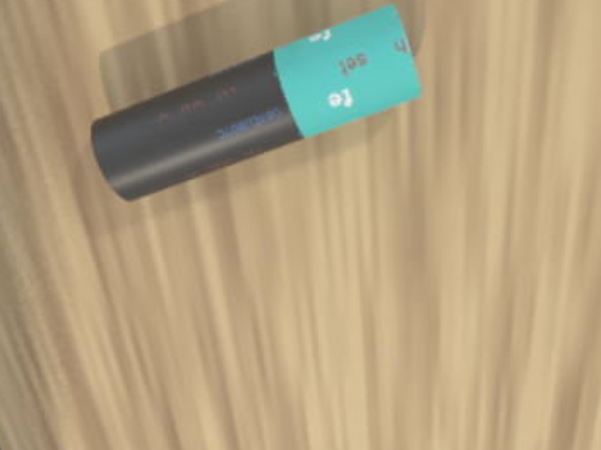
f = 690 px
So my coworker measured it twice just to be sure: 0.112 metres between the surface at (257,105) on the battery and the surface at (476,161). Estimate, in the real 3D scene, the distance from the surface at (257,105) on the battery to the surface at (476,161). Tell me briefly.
According to the information above, 0.112 metres.
